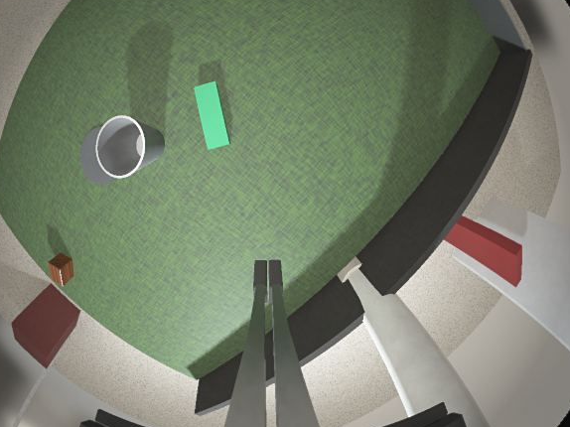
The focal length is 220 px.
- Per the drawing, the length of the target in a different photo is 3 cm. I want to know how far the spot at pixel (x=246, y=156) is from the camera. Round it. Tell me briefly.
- 34 cm.
